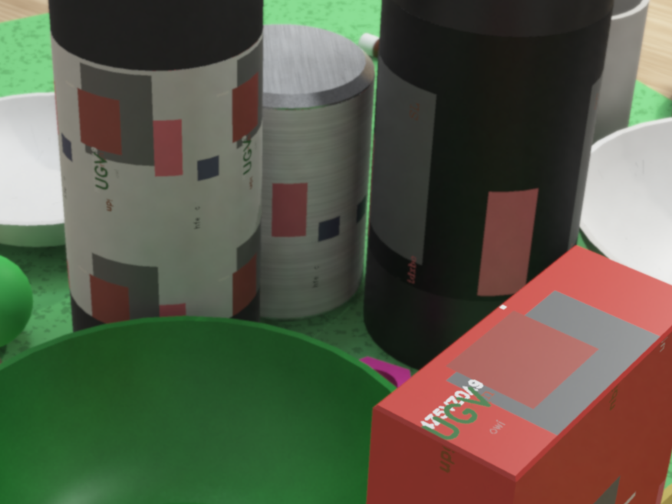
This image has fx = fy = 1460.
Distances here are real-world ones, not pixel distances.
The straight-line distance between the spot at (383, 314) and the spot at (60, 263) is 0.16 m.
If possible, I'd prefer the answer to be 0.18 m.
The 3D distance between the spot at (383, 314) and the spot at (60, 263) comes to 0.16 m.
